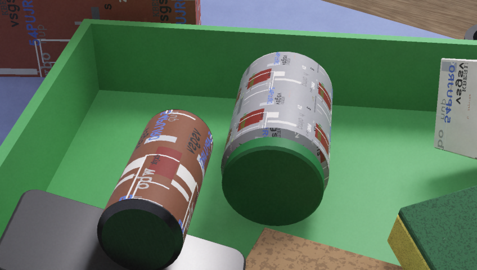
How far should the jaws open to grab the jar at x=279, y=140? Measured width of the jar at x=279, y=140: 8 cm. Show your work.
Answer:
True span = 8.0 cm, as given
Answer: 8.0 cm
